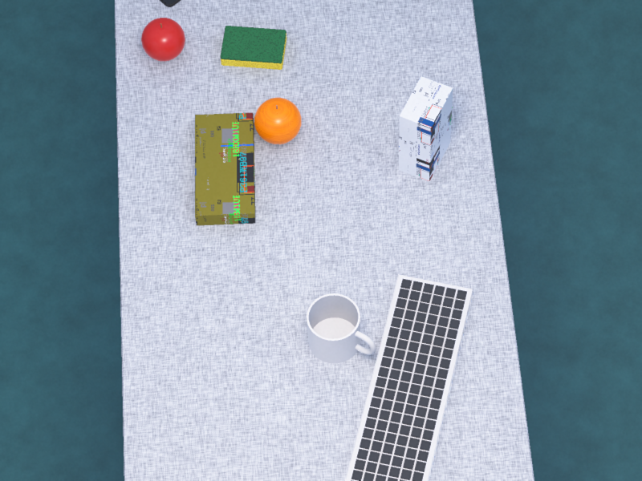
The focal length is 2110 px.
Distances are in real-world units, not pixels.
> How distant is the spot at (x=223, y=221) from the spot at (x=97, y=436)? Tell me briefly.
I'd say 0.88 meters.
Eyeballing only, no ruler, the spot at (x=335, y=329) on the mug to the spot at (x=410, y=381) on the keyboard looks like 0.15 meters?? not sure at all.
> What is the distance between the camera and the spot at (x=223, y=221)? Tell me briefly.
I'd say 3.62 meters.
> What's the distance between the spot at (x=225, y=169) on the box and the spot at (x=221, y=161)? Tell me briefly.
0.02 meters
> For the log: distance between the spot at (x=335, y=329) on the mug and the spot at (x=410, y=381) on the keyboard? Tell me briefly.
About 0.16 meters.
